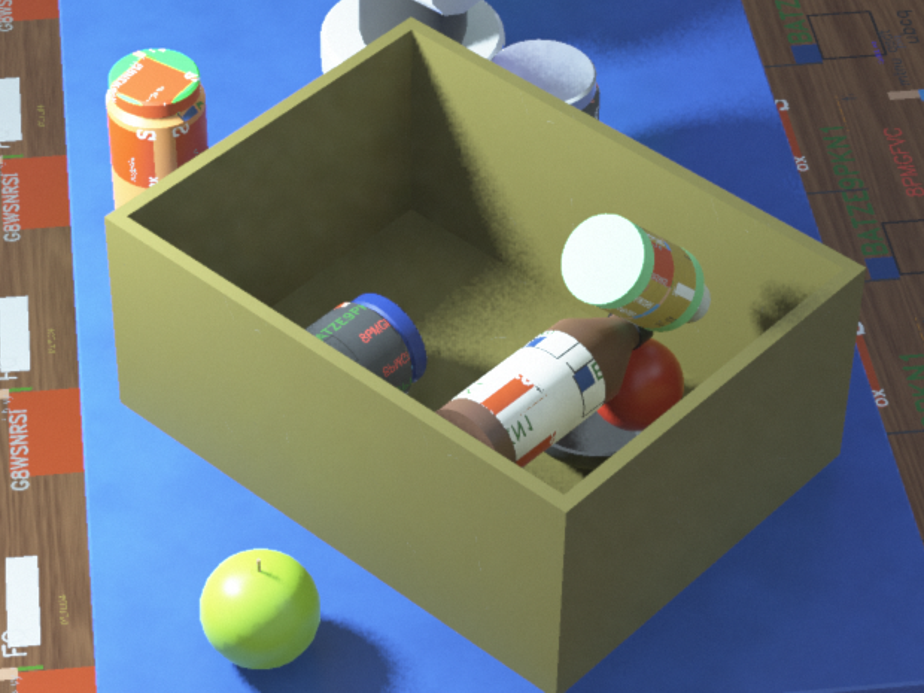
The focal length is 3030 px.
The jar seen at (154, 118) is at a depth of 2.14 metres.
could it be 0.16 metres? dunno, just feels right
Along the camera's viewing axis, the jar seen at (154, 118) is 2.14 metres out.
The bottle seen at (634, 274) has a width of 0.06 metres.
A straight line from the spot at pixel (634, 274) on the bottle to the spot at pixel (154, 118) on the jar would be 0.42 metres long.
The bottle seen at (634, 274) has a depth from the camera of 1.9 metres.
